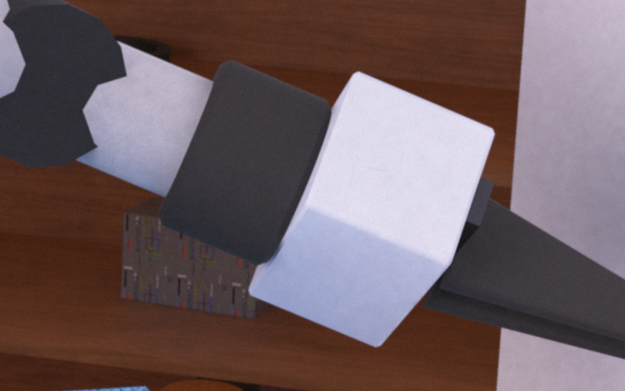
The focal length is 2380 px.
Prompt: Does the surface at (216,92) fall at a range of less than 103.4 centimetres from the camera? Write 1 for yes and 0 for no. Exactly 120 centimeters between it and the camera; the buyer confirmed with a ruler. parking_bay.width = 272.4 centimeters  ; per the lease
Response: 0

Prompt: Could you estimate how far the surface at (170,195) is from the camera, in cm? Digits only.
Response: 120.3

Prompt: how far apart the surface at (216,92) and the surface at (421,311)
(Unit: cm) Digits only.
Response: 169.5

